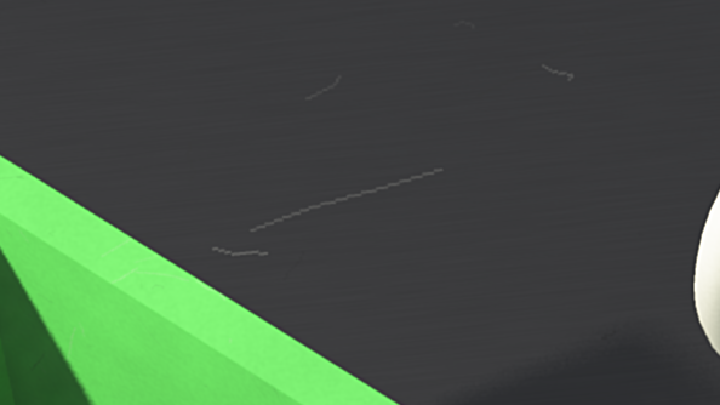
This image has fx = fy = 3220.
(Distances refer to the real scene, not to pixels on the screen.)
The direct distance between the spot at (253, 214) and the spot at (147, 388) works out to 0.14 m.
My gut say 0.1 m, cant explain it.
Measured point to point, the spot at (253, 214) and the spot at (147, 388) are 0.14 m apart.
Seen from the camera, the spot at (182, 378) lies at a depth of 0.46 m.
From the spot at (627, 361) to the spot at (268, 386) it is 0.16 m.
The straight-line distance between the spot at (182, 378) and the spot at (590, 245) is 0.16 m.
